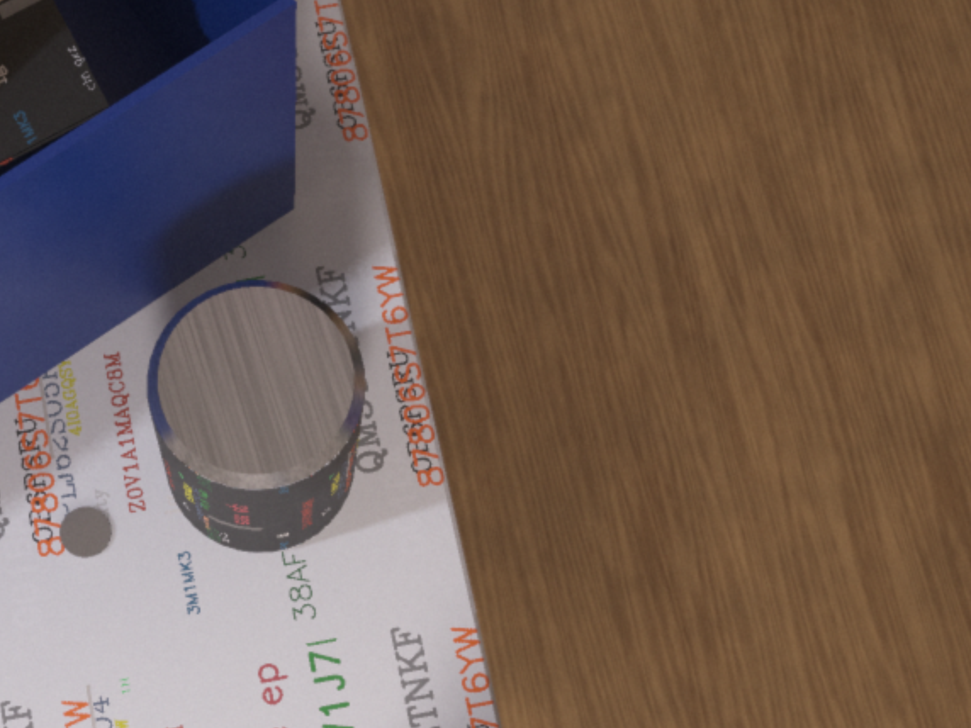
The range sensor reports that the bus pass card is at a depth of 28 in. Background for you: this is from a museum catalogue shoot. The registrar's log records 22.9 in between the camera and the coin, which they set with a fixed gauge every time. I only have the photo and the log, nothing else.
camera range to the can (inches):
19.7
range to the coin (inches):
22.9
